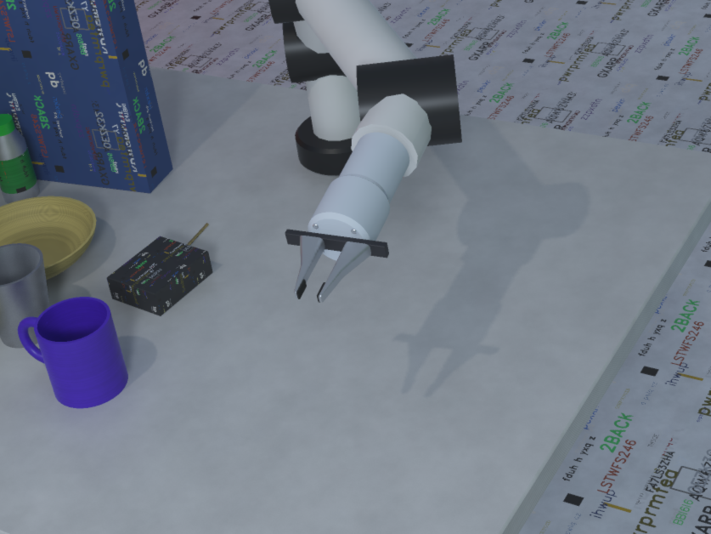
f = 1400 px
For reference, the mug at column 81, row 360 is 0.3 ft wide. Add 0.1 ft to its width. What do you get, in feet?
That comes to 0.4 ft.

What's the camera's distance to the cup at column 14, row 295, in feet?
Measured from the camera, the cup at column 14, row 295 is 5.7 ft away.

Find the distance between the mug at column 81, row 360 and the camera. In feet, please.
The camera sees the mug at column 81, row 360 at a depth of 5.4 ft.

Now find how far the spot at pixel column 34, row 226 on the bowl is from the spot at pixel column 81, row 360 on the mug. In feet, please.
In the real scene, the spot at pixel column 81, row 360 on the mug and the spot at pixel column 34, row 226 on the bowl are separated by 1.4 ft, point to point.

